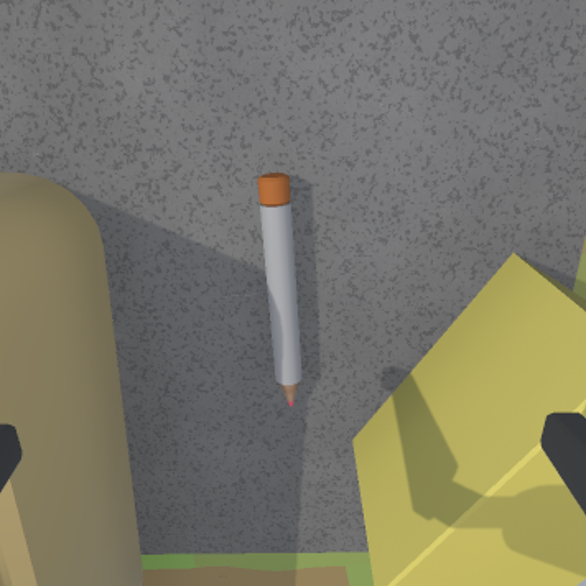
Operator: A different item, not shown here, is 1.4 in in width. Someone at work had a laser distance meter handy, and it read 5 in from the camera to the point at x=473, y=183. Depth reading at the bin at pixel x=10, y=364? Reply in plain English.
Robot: Seen from the camera, the bin at pixel x=10, y=364 lies at a depth of 3.7 in.
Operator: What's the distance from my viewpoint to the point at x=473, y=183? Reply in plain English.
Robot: In camera coordinates, the point at x=473, y=183 has a depth of 5 in.
